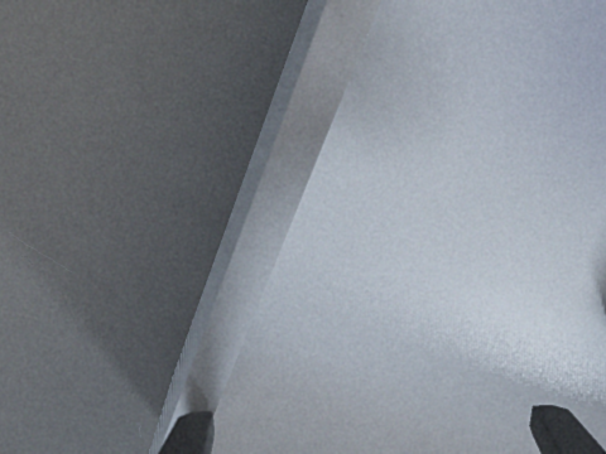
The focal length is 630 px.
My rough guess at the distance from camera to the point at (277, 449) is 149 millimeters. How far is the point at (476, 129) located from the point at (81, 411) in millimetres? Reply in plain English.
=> Roughly 156 millimeters.
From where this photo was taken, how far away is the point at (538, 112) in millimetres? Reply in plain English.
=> Maybe 169 millimeters.
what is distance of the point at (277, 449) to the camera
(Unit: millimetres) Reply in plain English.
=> The point at (277, 449) sits about 215 millimeters away.
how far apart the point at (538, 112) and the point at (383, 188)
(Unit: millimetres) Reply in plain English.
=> Just about 46 millimeters.
